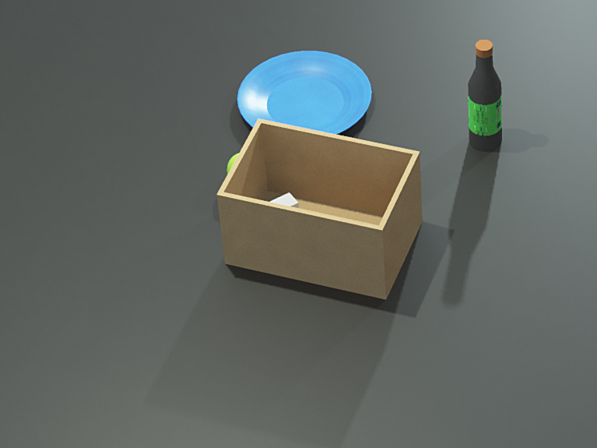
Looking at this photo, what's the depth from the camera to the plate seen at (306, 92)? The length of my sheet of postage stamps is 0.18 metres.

About 4.8 metres.

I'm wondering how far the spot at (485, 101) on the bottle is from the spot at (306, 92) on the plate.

About 0.39 metres.

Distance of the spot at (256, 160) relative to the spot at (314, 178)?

About 0.11 metres.

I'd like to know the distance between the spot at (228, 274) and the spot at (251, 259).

About 0.05 metres.

